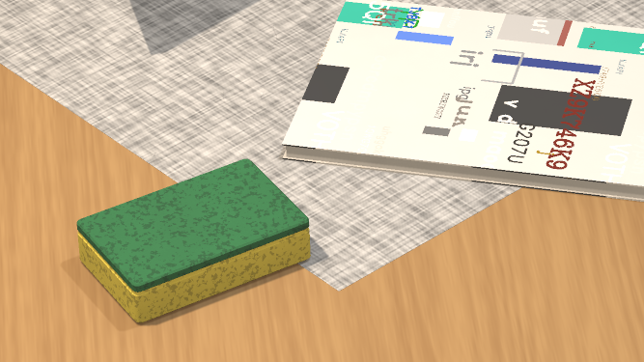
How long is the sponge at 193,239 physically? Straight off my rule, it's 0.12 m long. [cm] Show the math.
Real size ≈ 12.0 cm, as given
No estimate is needed, so the answer is 12.0 cm.
